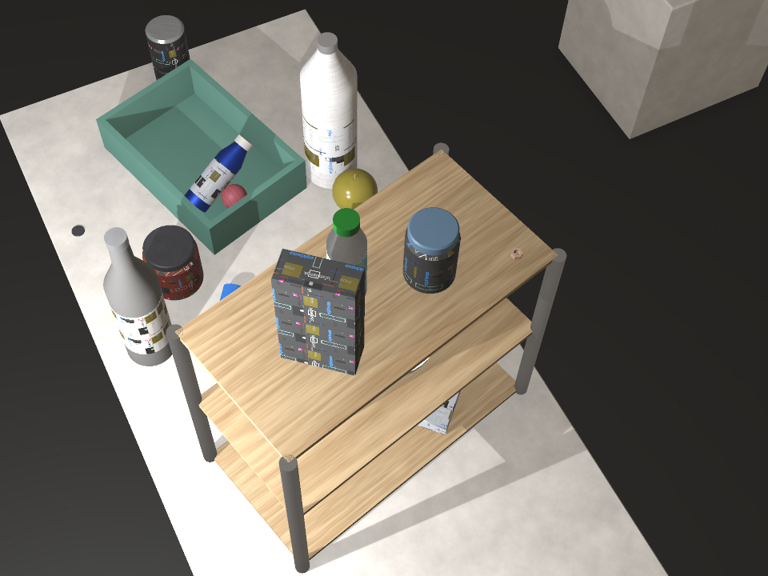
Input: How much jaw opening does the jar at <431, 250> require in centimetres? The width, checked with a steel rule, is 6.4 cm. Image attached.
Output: 6.4
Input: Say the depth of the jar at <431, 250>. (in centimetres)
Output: 128
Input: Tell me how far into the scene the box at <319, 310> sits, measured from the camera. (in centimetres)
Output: 119.4
